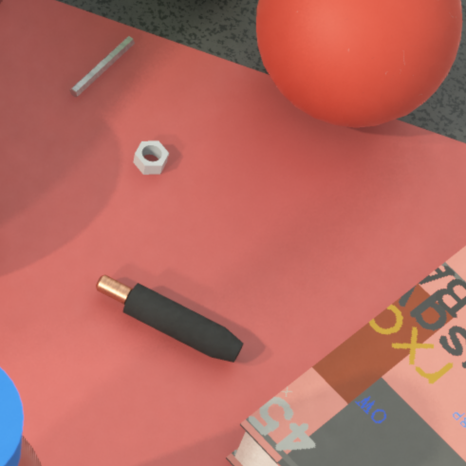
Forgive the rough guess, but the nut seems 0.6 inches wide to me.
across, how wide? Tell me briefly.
The nut has a width of 0.4 inches.
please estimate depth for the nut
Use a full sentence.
The camera sees the nut at a depth of 17.4 inches.
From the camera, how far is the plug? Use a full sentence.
The range from the camera to the plug is 16 inches.
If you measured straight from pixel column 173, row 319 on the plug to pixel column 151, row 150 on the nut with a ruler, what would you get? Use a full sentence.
Measured point to point, pixel column 173, row 319 on the plug and pixel column 151, row 150 on the nut are 2.6 inches apart.
